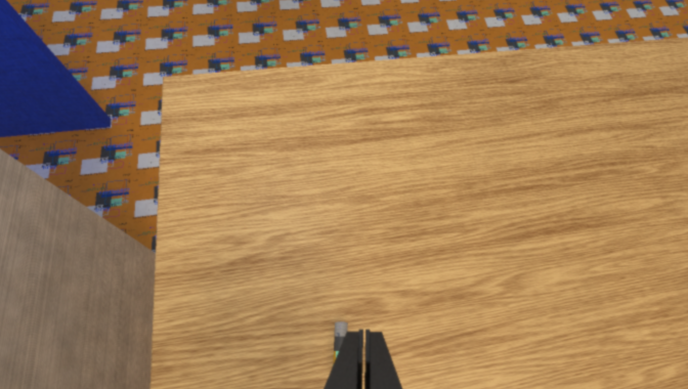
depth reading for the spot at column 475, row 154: 523 millimetres
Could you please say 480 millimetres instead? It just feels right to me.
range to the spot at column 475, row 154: 523 millimetres
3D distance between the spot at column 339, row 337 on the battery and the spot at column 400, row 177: 217 millimetres
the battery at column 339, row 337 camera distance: 404 millimetres
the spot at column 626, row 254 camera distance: 464 millimetres
